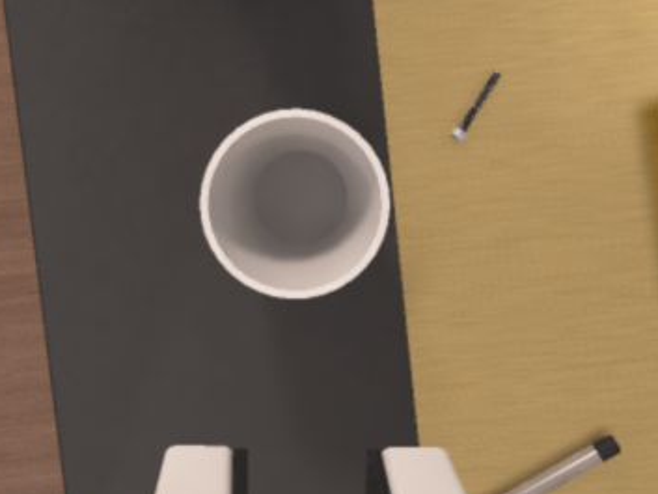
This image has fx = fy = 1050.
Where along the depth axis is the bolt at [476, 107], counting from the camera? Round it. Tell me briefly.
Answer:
Somewhere near 52 centimeters.
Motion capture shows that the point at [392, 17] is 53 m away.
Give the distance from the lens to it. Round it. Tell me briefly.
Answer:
Roughly 53 centimeters. The 53 m figure must have the wrong number or unit.
